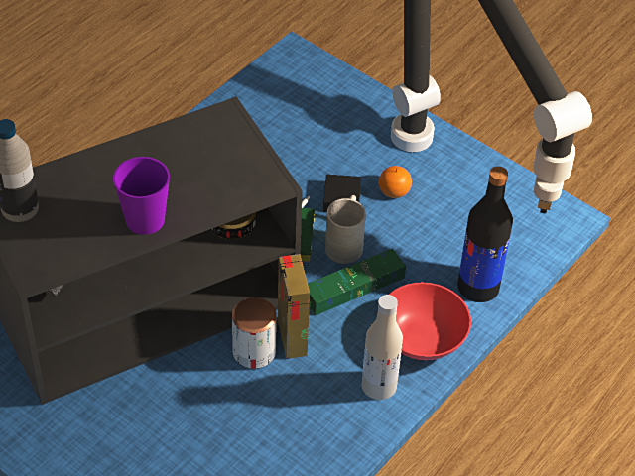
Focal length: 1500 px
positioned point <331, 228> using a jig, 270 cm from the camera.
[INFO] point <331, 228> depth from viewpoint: 270 cm
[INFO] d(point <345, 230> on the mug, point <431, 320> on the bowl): 22 cm
